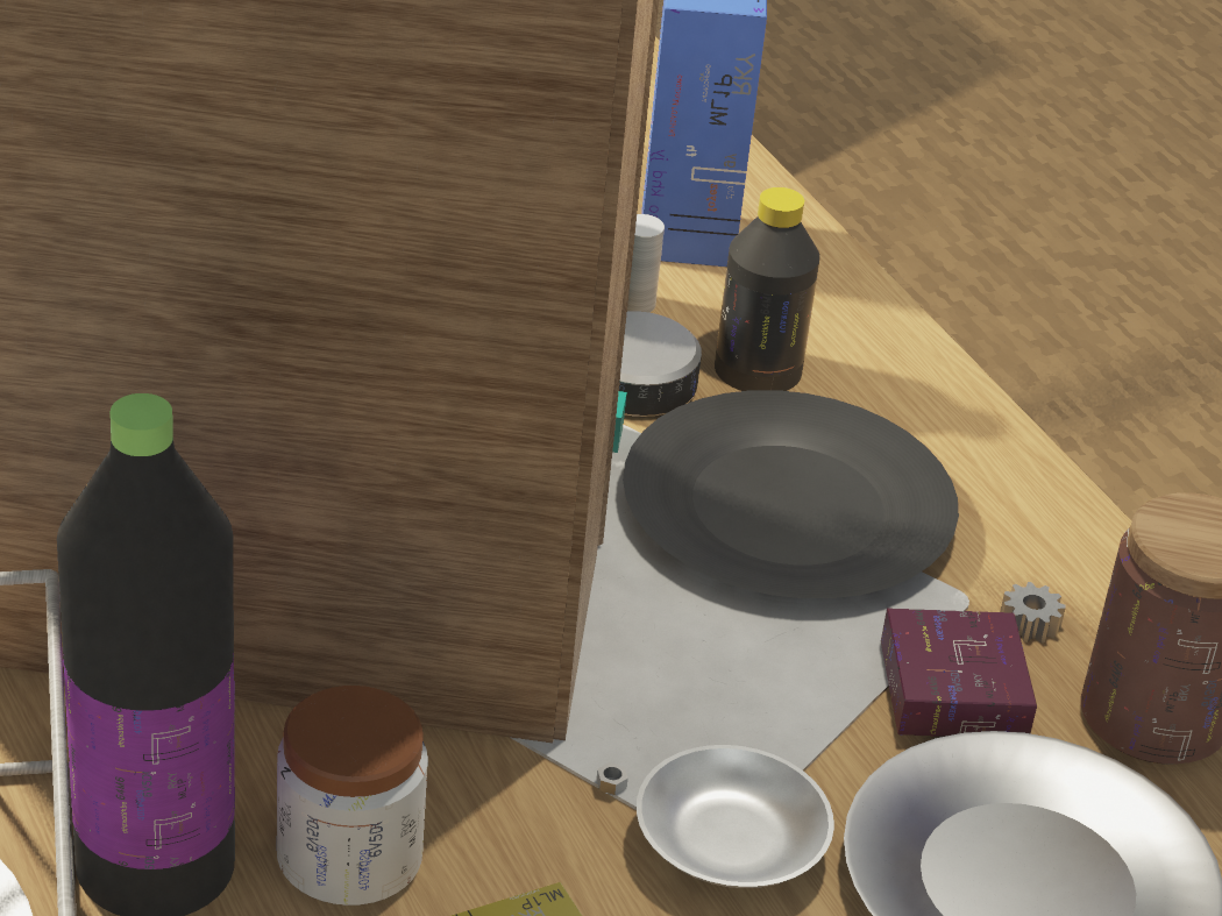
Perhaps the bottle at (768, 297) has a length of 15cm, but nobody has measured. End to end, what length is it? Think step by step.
Depth ≈ 183.1 cm
Endpoints: (756, 389), (783, 188)
Apparent span = √((783 - 756)² + (389 - 188)²) = 203 px
Focal length ≈ 2690 px
Real span = depth · apparent span / focal length = 183.1 · 203 / 2690 = 13.8 cm
